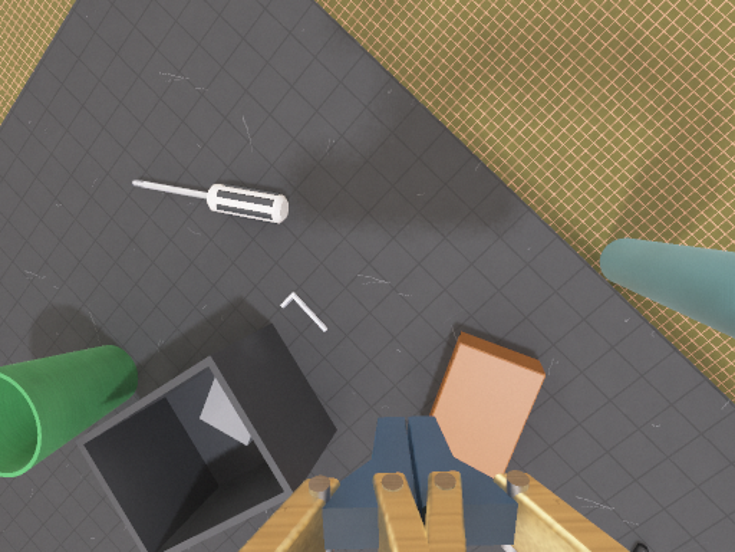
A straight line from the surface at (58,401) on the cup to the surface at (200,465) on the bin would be 125 mm long.
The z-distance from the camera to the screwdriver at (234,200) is 331 mm.
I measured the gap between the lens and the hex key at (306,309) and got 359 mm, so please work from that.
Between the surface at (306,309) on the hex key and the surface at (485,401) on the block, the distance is 152 mm.
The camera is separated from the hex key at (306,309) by 359 mm.
